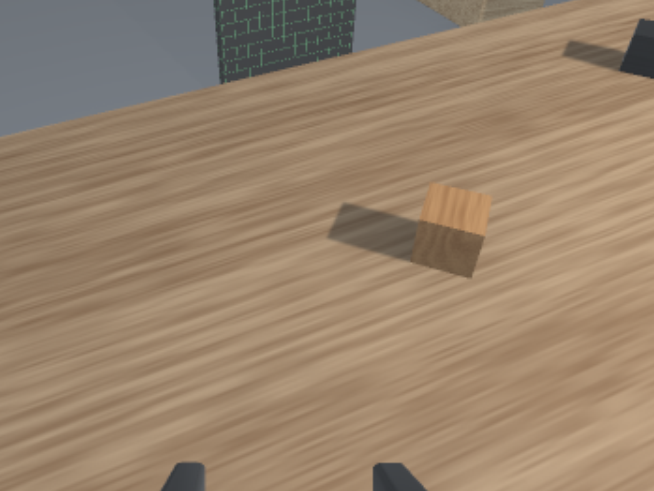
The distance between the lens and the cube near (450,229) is 289 mm.
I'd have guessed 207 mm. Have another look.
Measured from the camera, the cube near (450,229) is 289 mm away.
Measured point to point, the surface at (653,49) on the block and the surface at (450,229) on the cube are 269 mm apart.
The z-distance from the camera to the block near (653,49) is 443 mm.
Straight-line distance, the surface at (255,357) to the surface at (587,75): 347 mm.
